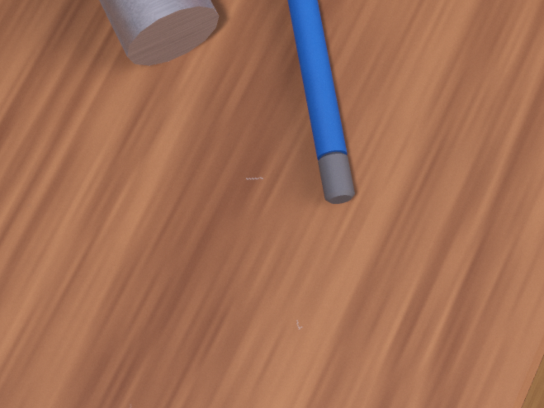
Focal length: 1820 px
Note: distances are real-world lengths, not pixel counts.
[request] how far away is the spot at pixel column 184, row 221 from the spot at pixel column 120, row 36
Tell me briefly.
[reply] Approximately 0.052 m.
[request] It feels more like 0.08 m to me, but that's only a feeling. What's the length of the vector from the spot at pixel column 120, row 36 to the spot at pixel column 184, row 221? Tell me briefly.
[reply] Somewhere around 0.052 m.
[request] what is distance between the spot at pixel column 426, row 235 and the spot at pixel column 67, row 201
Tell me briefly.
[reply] Somewhere around 0.096 m.
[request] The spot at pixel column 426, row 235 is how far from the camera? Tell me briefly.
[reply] Maybe 0.479 m.
